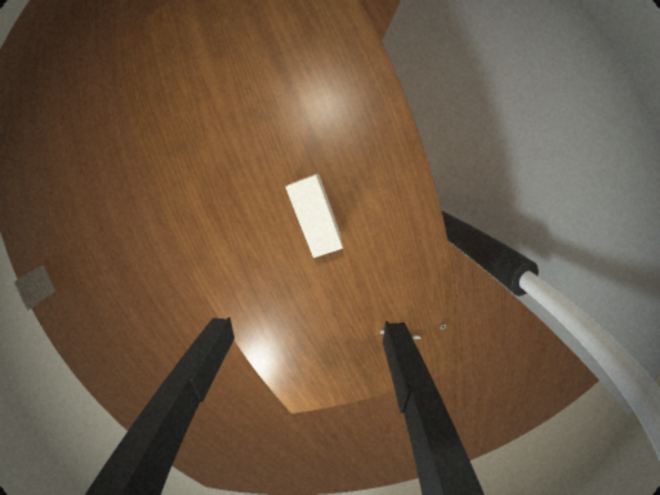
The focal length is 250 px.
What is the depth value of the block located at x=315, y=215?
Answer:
36 cm
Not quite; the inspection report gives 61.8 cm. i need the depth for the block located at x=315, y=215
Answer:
61.8 cm
